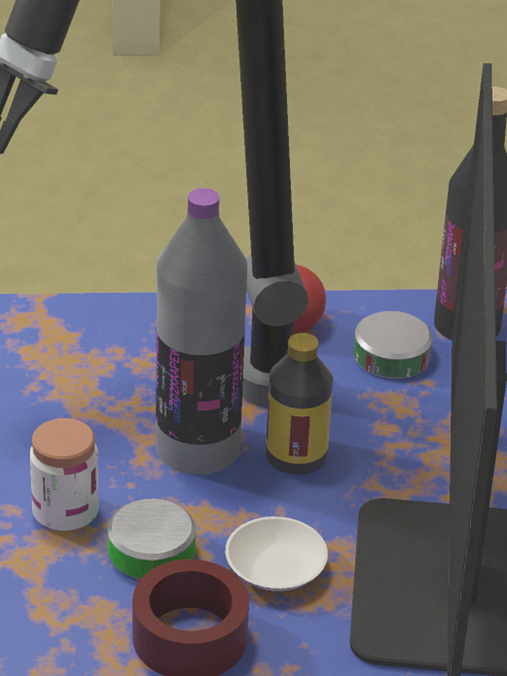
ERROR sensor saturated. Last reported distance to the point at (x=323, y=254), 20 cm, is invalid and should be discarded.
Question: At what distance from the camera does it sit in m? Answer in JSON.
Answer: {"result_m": 3.95}

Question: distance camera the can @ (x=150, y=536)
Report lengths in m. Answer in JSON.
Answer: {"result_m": 1.88}

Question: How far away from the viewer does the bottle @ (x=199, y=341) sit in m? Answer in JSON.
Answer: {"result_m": 1.9}

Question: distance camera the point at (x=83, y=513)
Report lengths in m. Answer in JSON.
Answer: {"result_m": 1.92}

